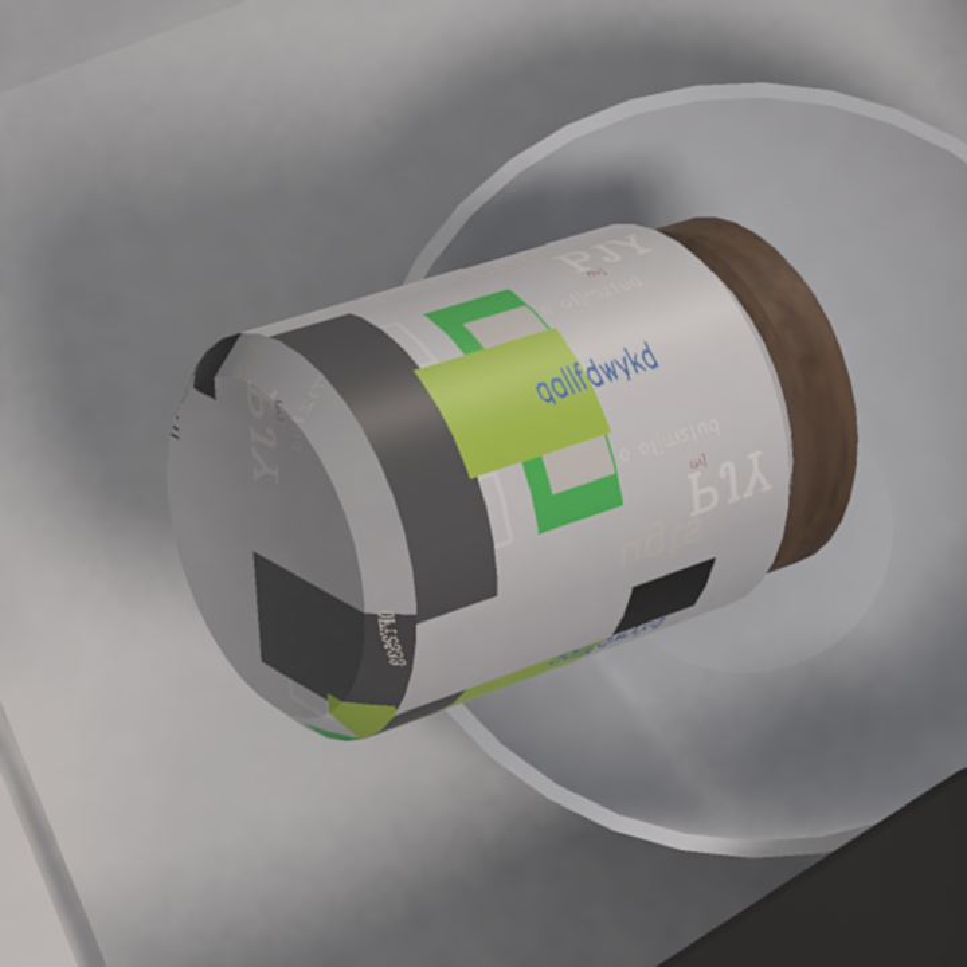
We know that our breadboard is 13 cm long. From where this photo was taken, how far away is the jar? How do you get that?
True size ≈ 12.0 cm
Edge pixels: (183, 571), (847, 372)
Size in the image = √((847 − 183)² + (571 − 372)²) = 693 px
Focal length ≈ 4080 px
Distance = focal length × true size / size in the image = 4080 × 12.0 / 693 = 70.6 cm
